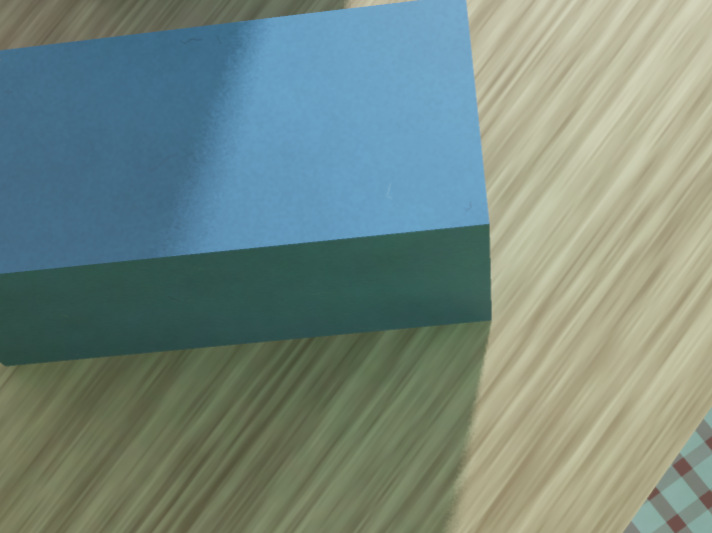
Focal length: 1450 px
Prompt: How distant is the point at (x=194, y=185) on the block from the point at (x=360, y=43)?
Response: It's about 0.034 m.

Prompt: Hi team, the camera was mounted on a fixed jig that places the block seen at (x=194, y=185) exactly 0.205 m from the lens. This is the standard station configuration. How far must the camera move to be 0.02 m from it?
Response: That comes to 0.185 m.

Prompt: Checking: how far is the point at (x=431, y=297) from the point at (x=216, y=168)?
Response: It comes to 0.045 m.

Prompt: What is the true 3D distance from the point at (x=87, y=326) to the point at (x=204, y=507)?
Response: 0.037 m

